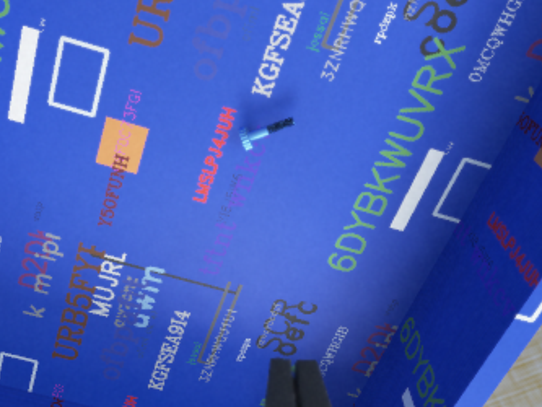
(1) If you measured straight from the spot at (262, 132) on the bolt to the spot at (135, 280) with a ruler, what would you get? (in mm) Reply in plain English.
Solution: Somewhere around 74 mm.
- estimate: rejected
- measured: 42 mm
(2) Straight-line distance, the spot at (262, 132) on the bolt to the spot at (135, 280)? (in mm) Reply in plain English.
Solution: No need to estimate: it's 42 mm.
